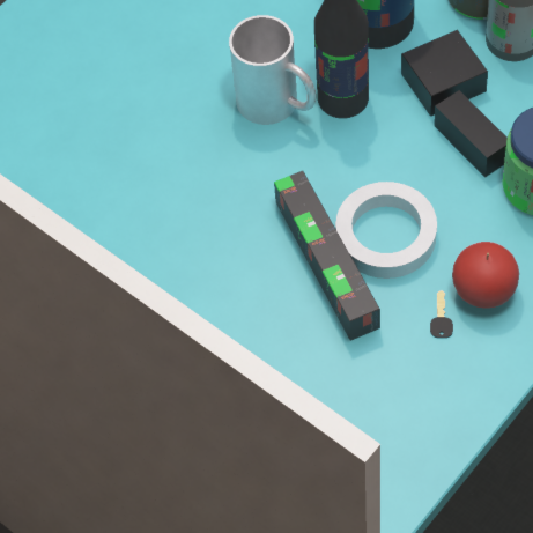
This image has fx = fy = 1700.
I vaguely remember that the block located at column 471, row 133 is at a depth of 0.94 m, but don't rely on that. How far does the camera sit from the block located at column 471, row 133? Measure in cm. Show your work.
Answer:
Actual size ≈ 4.9 cm
Edges: (456, 148), (486, 118)
Size in the image = √((486 − 456)² + (148 − 118)²) = 42 px
Distance = focal length × actual size / size in the image = 1700 × 4.9 / 42 = 198.3 cm
